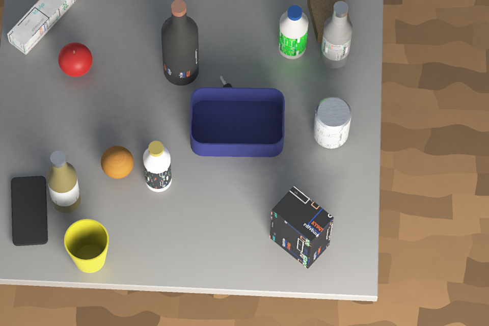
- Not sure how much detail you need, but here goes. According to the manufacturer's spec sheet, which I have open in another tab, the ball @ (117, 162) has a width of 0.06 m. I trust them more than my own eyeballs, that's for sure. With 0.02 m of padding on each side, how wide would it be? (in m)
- 0.1 m
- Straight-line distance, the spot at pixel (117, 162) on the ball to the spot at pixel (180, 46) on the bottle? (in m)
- 0.25 m
